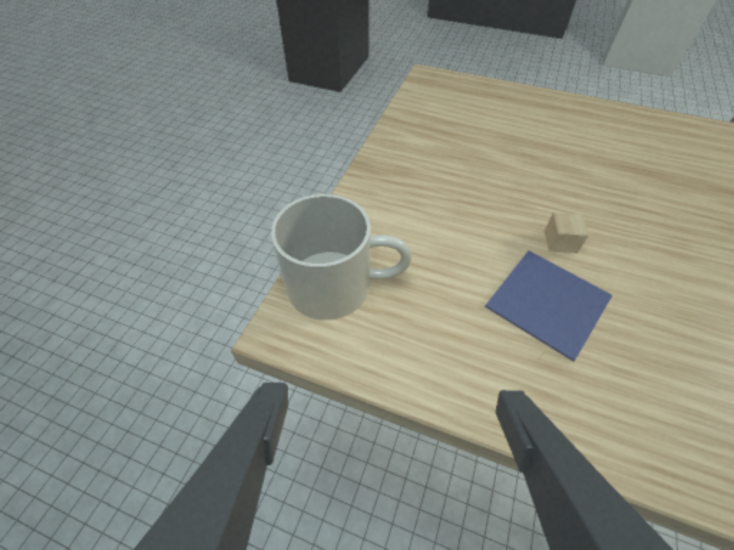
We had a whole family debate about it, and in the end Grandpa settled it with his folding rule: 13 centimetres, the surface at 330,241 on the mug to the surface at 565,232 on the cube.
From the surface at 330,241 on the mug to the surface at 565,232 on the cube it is 13 centimetres.
